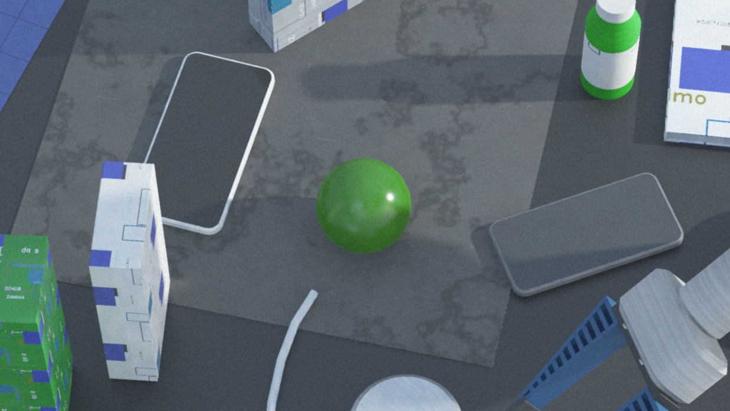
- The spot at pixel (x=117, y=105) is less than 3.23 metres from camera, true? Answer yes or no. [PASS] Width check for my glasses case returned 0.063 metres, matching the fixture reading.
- Yes
